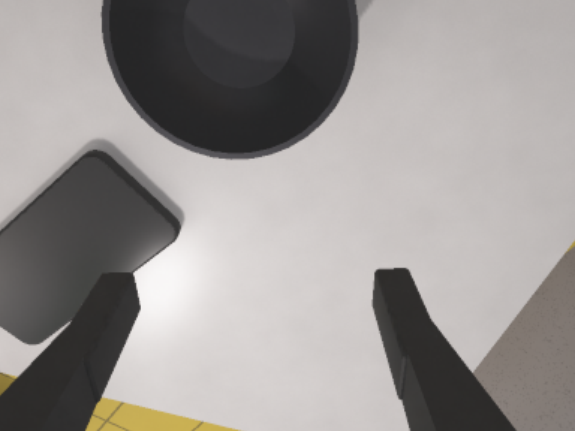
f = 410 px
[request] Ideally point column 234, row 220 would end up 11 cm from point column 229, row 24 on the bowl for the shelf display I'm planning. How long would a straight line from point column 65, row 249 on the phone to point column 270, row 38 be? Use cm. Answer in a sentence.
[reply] The Euclidean distance from point column 65, row 249 on the phone to point column 270, row 38 measures 17.1 cm.
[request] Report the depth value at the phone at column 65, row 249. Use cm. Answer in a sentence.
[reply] Measured from the camera, the phone at column 65, row 249 is 24.5 cm away.
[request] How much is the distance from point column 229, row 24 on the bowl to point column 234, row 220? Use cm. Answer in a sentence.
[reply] The direct distance between point column 229, row 24 on the bowl and point column 234, row 220 works out to 11.1 cm.
